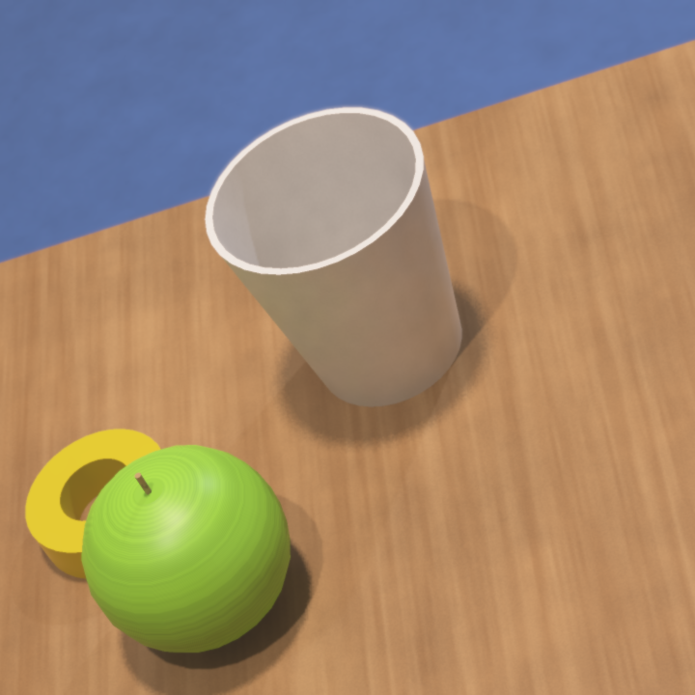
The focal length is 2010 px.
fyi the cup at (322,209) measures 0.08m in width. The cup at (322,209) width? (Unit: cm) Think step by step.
Real size ≈ 8.0 cm (given)
There's nothing to calculate: the width is 8.0 cm.
